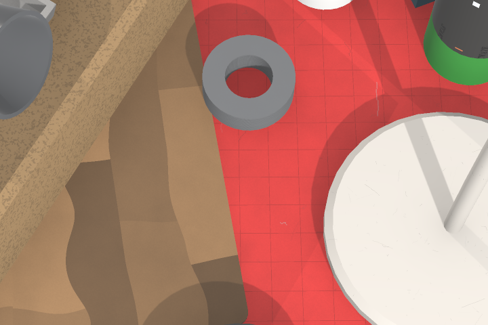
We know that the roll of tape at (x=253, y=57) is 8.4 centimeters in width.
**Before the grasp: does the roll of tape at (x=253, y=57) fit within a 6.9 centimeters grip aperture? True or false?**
false

